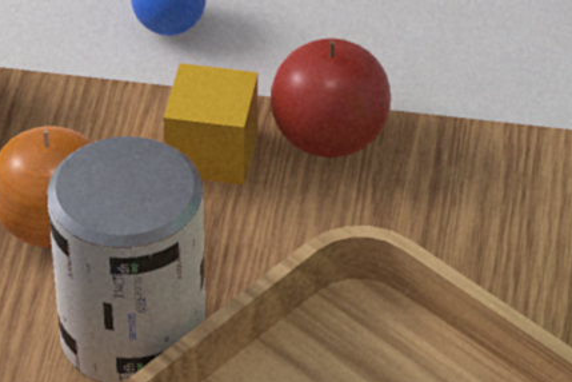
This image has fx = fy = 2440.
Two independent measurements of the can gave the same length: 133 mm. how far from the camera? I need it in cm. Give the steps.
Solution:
Actual size ~ 13.3 cm (your figure)
Opposite edges: (122, 136), (132, 374)
Size in the image = sqrt((132 - 122)**2 + (374 - 136)**2) = 238 px
Distance from the camera = focal length * actual size / size in the image = 2440 * 13.3 / 238 = 136.4 cm
